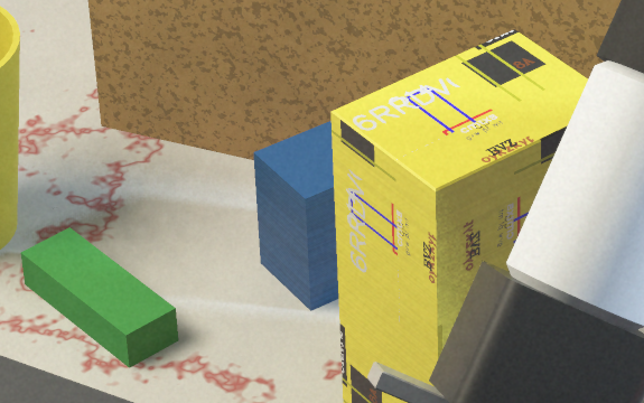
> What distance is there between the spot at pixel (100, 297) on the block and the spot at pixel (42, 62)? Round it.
0.22 meters
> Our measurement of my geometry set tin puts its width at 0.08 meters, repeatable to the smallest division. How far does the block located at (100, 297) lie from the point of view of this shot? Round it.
1.19 meters
